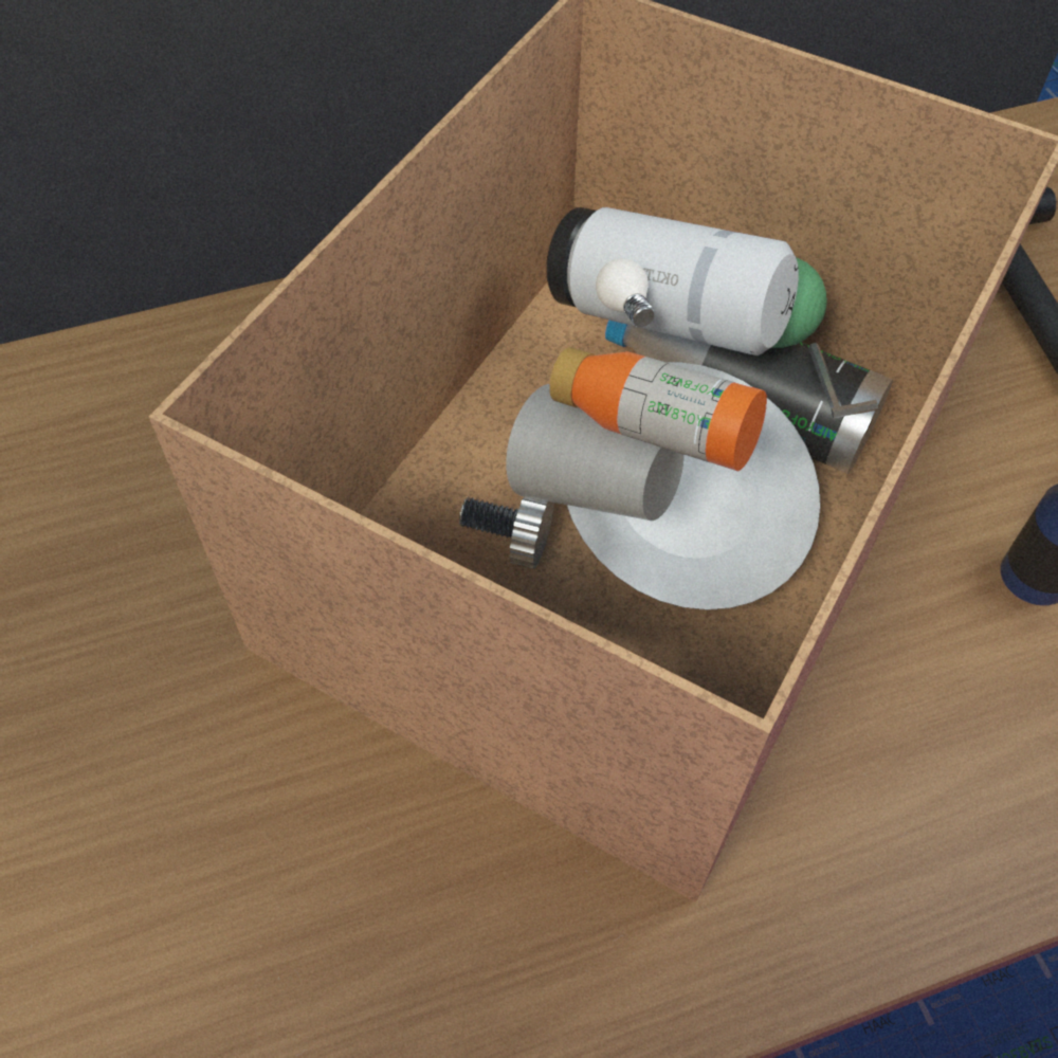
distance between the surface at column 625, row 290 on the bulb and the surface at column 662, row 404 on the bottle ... 0.101 meters
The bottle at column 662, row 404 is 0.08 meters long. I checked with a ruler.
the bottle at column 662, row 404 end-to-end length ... 0.08 meters
